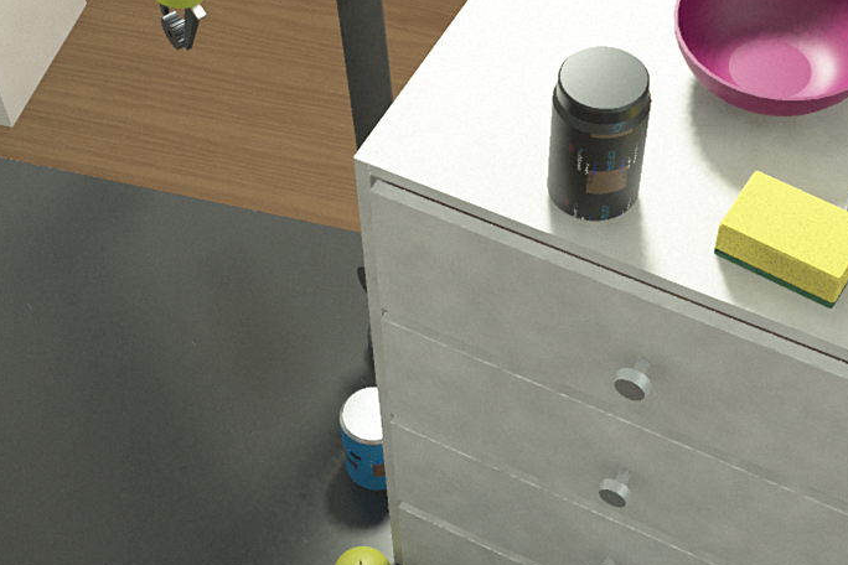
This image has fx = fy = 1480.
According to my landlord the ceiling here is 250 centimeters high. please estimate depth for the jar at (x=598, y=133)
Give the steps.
True size ~ 12.4 cm
Opposite edges: (593, 220), (605, 46)
Size in pixels = sqrt((605 - 593)**2 + (220 - 46)**2) = 174 px
Distance from the camera = focal length * true size / size in pixels = 1480 * 12.4 / 174 = 105.5 cm
